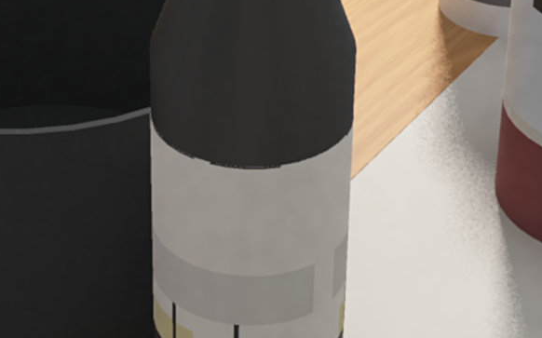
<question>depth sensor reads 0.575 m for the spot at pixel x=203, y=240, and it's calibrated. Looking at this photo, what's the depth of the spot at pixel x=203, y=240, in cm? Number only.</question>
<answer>57.5</answer>
